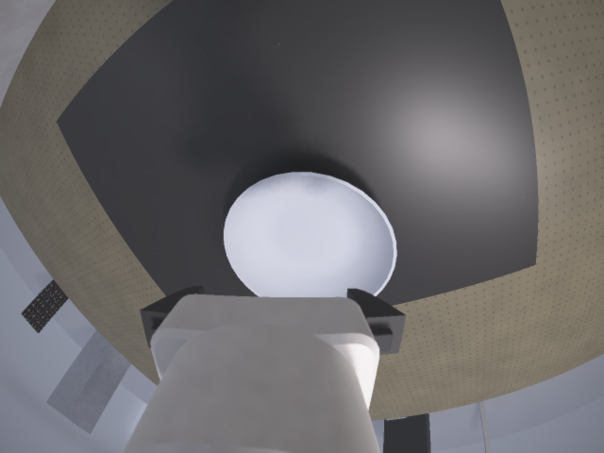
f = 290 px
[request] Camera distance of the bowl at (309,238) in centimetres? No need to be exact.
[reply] 31 cm
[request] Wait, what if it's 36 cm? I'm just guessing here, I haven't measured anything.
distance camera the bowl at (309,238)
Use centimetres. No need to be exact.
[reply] 31 cm
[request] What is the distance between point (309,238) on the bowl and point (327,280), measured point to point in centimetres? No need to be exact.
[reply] 6 cm
